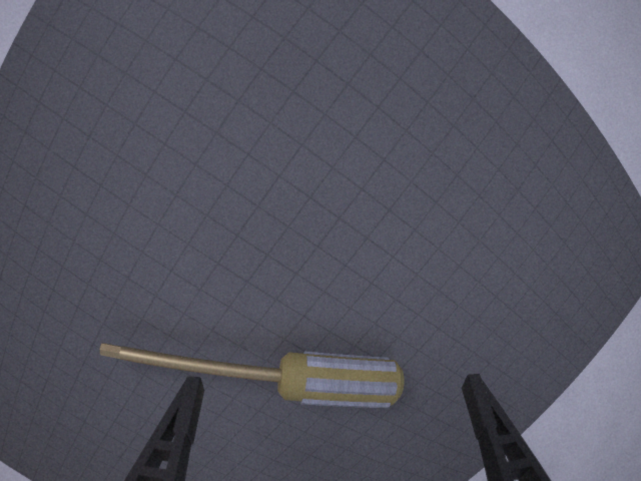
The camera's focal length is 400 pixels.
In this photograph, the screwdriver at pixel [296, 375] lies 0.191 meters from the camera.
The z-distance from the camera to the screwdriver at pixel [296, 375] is 0.191 meters.
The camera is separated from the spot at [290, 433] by 0.235 meters.
